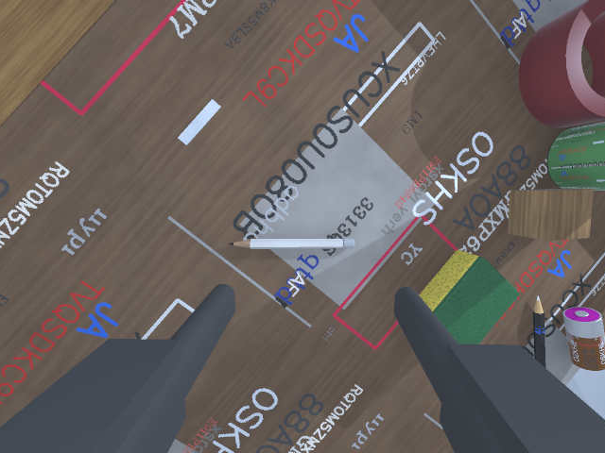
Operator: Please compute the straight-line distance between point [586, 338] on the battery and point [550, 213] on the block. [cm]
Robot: approximately 16.3cm
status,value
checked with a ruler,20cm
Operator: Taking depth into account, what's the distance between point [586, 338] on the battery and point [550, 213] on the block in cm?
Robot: 20cm
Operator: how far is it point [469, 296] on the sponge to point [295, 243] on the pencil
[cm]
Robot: approximately 20.7cm
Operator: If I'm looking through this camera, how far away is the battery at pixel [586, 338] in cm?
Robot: approximately 37.9cm
